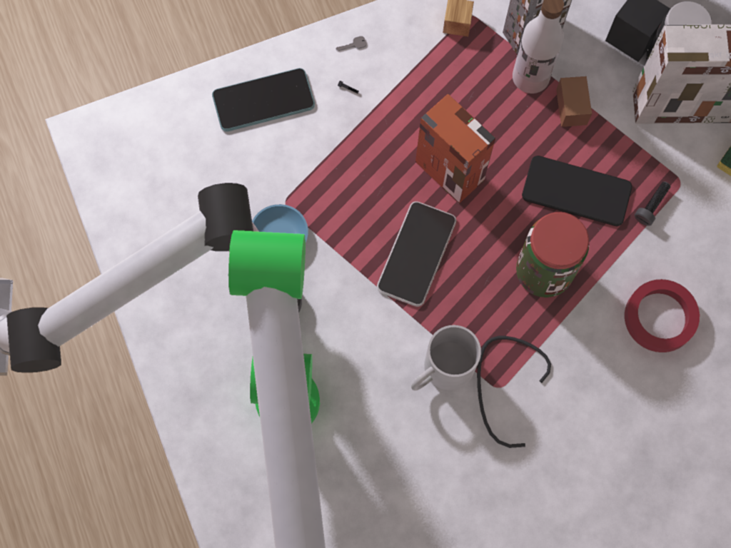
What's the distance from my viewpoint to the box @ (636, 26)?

The box @ (636, 26) sits about 6.2 feet away.

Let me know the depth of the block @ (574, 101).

Estimated at 6.3 feet.

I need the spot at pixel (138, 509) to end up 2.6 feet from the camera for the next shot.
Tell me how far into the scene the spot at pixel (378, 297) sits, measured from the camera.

The camera is 6.1 feet from the spot at pixel (378, 297).

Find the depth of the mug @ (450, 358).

It's roughly 6 feet from the lens.

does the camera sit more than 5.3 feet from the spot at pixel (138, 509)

yes

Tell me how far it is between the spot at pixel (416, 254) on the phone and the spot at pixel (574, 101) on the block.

About 1.1 feet apart.

